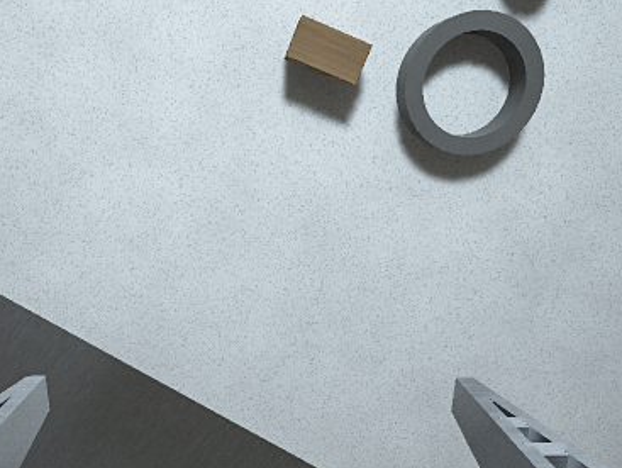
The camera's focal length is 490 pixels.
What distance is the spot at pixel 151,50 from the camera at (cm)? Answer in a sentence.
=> It's 36.2 cm away.
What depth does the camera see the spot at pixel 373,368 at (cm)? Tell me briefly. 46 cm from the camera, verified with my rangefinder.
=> Using the given value, 46 cm.
